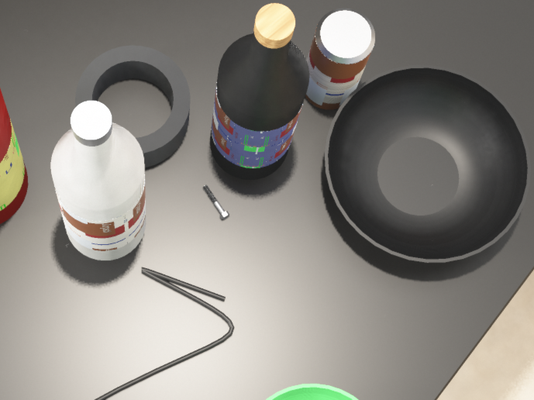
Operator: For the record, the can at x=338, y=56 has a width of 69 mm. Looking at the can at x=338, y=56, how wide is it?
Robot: 69 mm
